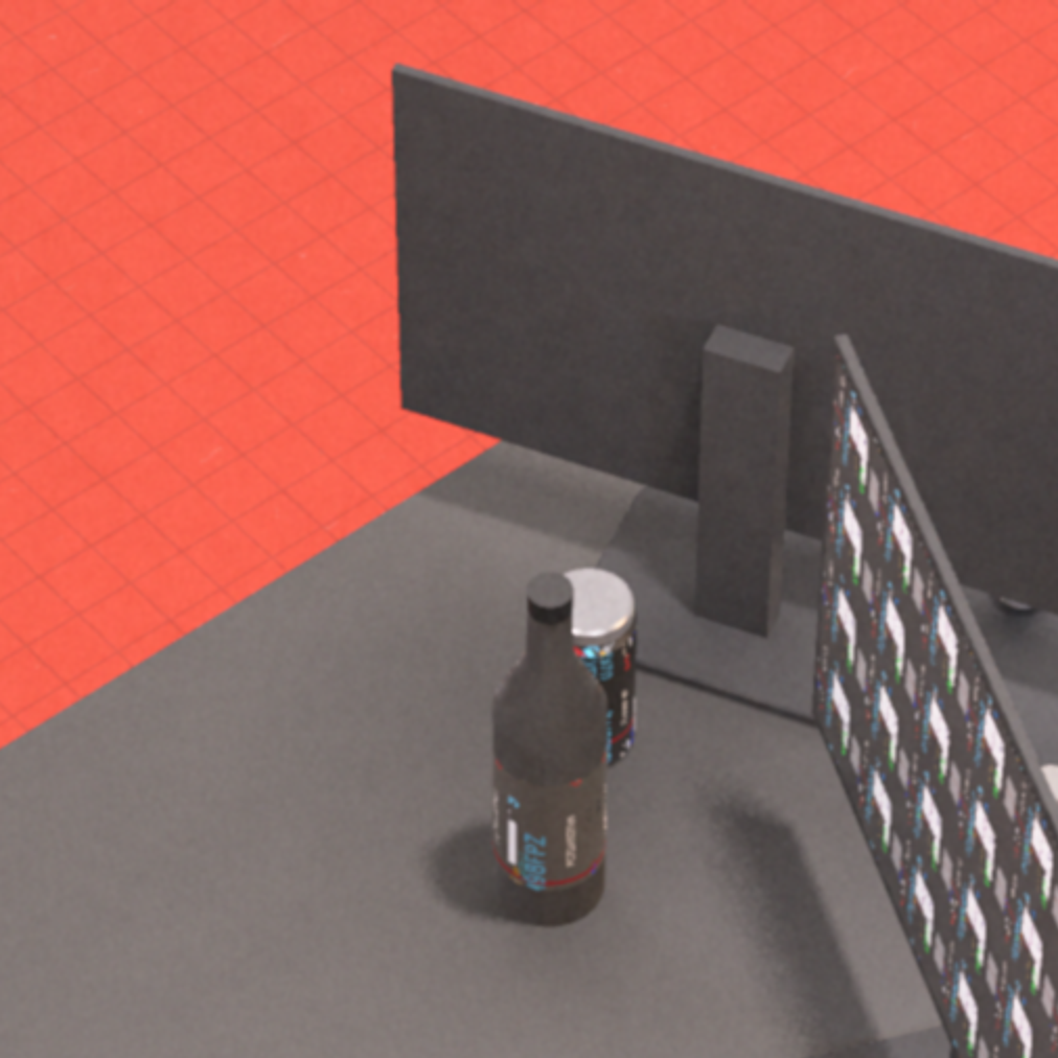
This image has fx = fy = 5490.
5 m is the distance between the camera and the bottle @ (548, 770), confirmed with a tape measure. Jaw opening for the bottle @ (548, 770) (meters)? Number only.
0.1
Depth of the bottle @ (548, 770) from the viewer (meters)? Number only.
5
